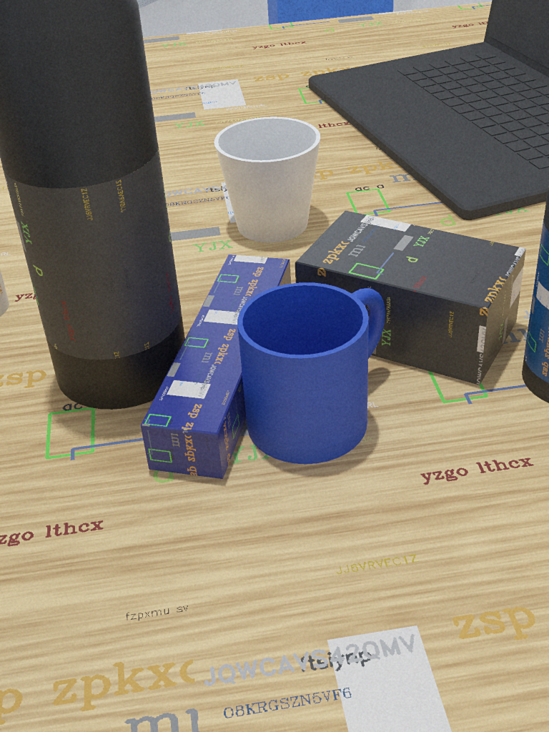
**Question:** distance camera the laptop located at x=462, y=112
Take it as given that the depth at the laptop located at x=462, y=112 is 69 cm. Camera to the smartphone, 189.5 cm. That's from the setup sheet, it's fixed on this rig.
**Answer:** The laptop located at x=462, y=112 is at a depth of 69 cm.

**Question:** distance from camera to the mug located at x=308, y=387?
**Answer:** The mug located at x=308, y=387 is at a depth of 39 cm.

